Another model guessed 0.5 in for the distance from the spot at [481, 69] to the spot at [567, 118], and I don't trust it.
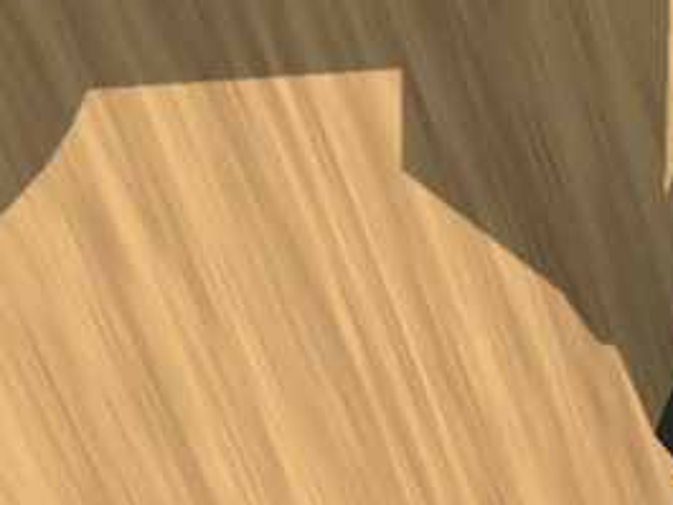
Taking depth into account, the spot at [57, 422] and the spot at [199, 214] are 1 in apart.
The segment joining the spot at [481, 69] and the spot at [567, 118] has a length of 0.4 in.
